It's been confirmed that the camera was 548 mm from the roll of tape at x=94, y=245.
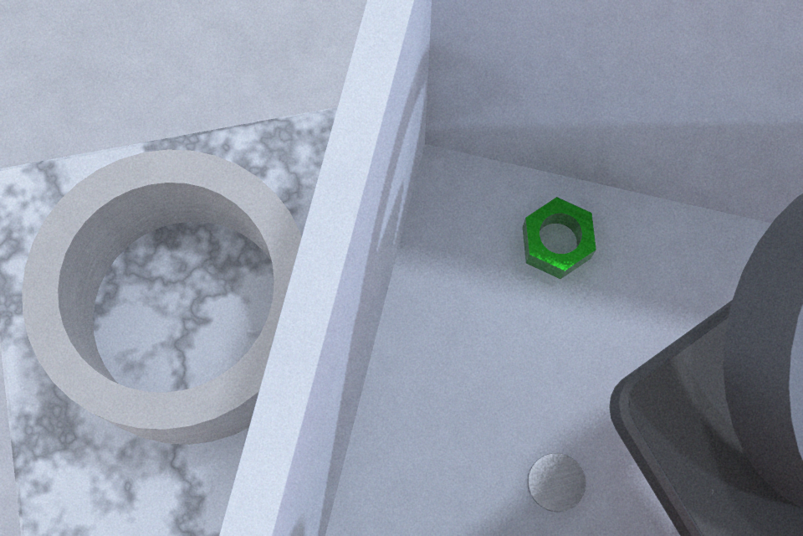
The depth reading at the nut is 570 mm.
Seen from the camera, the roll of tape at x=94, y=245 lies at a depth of 548 mm.
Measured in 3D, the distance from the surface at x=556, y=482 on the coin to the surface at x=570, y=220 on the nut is 126 mm.
